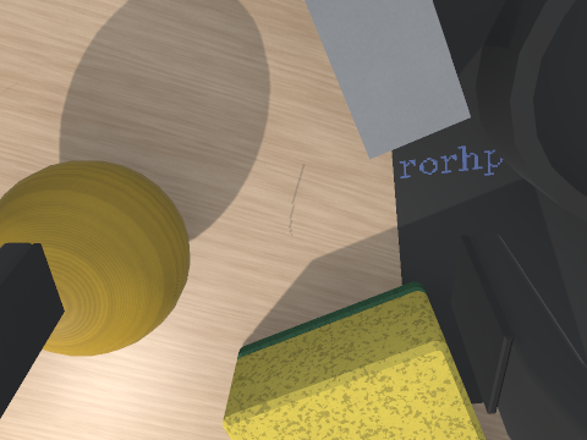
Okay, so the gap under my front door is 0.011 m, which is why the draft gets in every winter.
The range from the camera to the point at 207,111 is 0.171 m.
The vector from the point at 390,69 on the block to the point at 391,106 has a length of 0.009 m.
